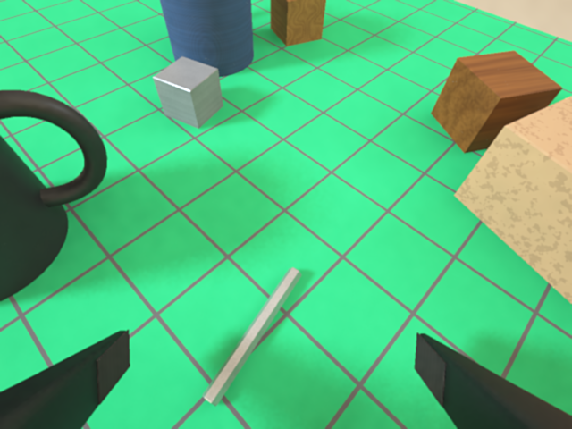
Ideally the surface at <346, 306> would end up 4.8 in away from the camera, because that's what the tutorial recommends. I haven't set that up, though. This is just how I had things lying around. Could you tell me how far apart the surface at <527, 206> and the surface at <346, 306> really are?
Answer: 4.1 in
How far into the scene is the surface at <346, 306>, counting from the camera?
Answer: 6.2 in
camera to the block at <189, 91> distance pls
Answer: 8 in
